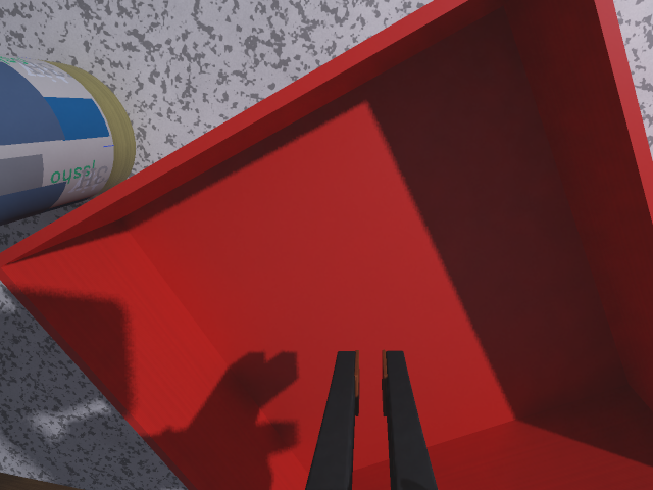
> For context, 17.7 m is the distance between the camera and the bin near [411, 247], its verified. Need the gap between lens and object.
17.7 m can't be right. It looks like about 17.7cm.
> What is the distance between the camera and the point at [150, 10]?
16.4cm
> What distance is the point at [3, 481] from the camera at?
136.8cm
